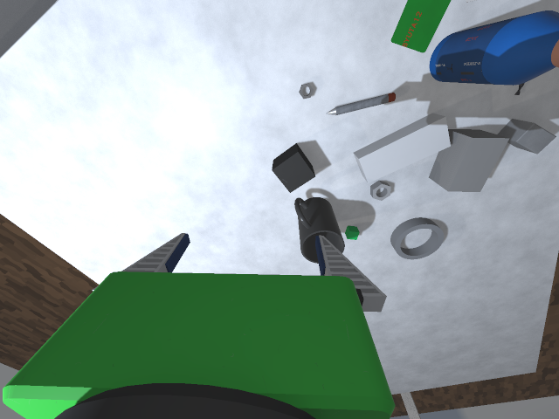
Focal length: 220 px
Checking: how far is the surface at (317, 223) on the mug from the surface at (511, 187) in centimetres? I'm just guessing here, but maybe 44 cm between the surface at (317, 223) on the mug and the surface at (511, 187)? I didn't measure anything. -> 39.2 cm
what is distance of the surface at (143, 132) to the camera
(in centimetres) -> 38.2 cm
